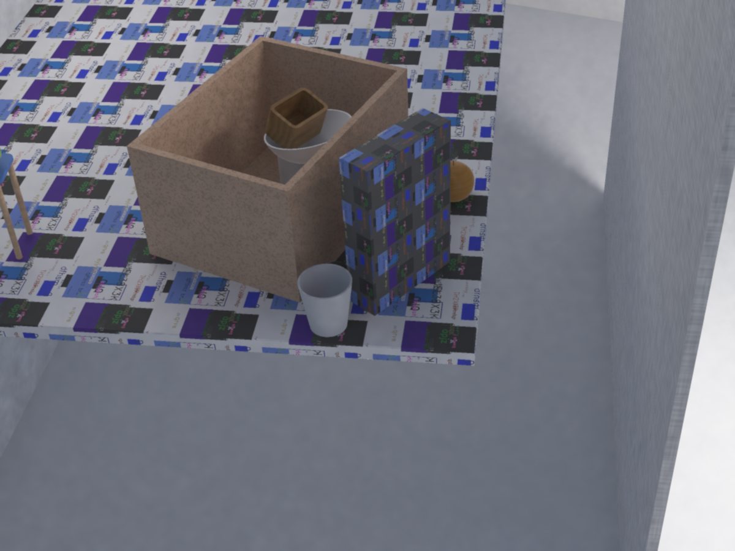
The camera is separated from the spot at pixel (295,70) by 2.04 m.
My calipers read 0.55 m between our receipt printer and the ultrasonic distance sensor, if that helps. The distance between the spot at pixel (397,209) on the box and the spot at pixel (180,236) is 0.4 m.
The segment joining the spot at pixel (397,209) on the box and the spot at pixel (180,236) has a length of 0.4 m.
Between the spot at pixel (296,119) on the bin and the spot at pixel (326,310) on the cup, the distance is 0.44 m.
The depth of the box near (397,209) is 1.74 m.
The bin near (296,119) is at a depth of 2.02 m.
